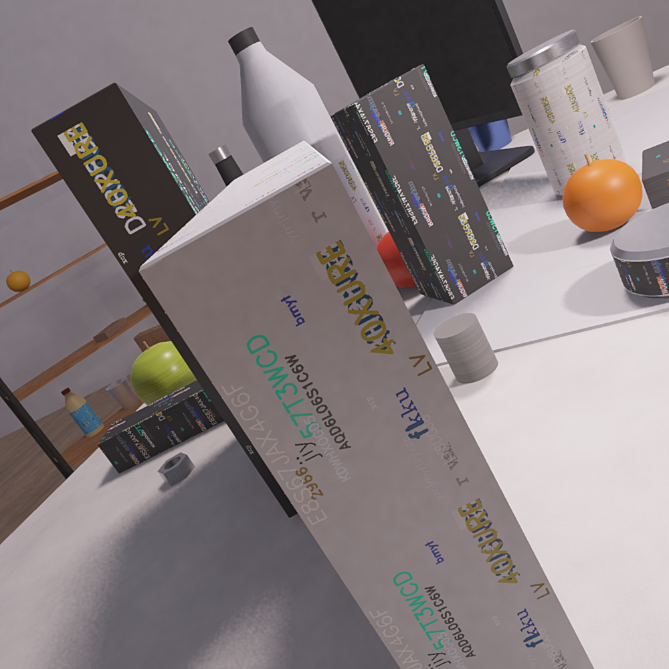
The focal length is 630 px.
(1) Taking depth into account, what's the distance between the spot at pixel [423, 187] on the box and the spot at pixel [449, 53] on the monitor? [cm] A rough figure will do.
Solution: 40
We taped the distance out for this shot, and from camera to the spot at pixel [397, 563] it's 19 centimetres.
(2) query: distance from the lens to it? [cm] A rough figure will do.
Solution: 19
